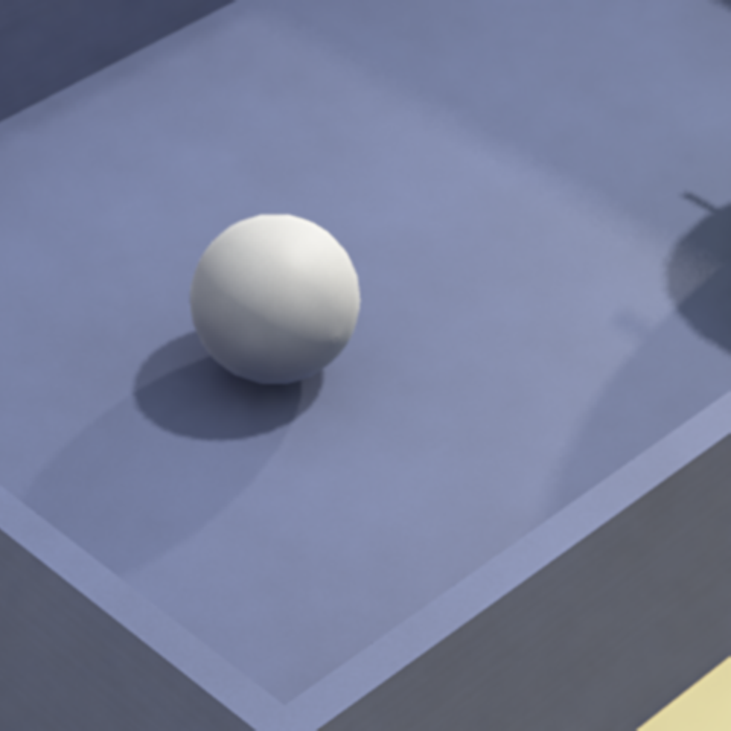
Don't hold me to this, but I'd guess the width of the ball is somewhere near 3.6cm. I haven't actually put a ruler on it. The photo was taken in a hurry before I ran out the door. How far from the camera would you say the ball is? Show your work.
True size: about 3.9 cm
Endpoints: (189, 299), (358, 299)
Apparent size = 358 - 189 = 169 px
Focal length: about 2720 px
Depth = focal length * true size / apparent size = 2720 * 3.9 / 169 = 62.8 cm
